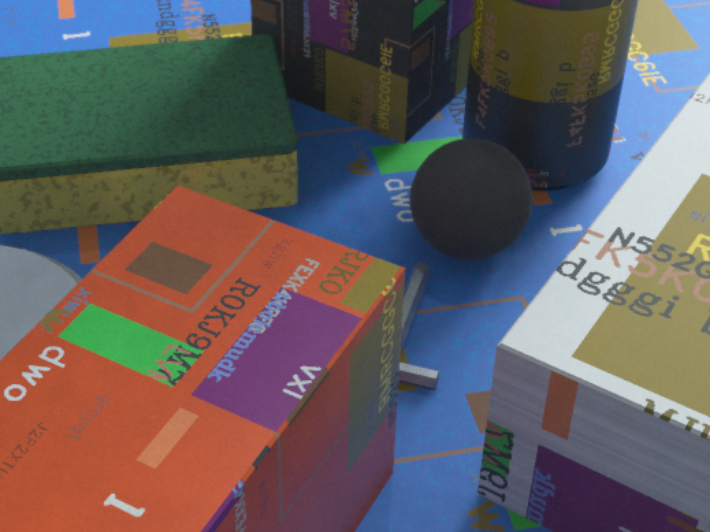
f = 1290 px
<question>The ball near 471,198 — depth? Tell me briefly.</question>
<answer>The camera is separated from the ball near 471,198 by 0.406 m.</answer>
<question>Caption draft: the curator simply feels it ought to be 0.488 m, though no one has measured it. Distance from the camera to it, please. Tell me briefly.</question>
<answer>The depth of the ball near 471,198 is 0.406 m.</answer>
